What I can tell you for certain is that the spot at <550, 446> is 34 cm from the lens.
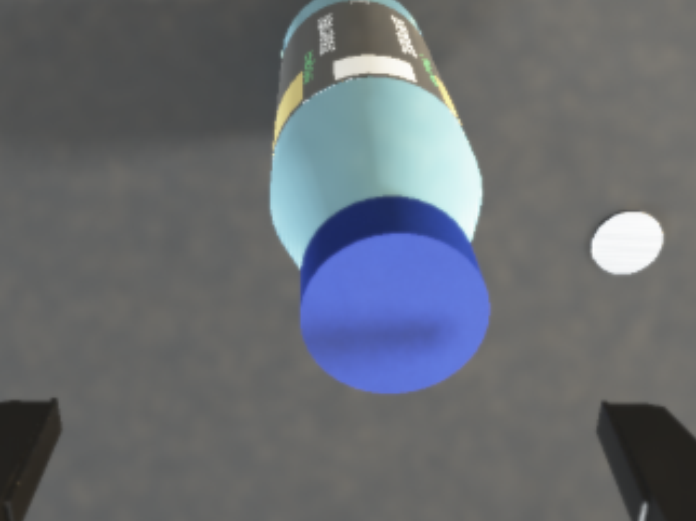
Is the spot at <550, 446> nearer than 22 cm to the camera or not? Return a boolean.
False
